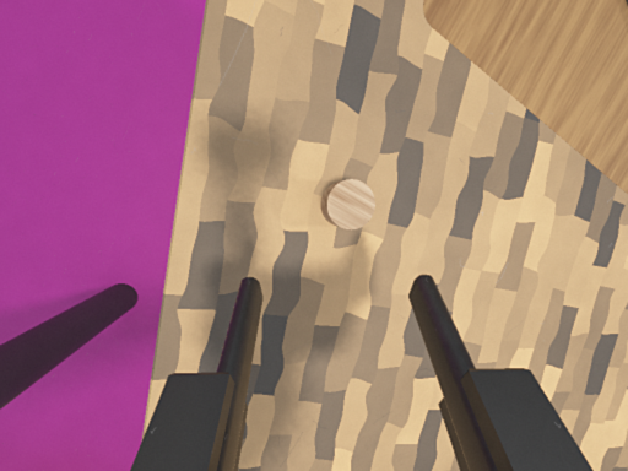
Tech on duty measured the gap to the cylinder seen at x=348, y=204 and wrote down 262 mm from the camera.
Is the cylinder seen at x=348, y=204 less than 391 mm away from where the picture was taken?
Yes

